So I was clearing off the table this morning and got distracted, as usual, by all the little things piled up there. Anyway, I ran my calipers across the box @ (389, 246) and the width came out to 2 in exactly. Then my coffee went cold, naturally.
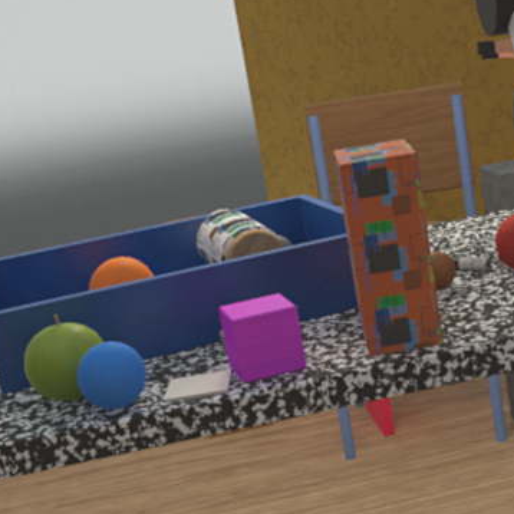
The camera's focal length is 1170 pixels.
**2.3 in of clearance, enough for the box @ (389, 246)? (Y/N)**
Y

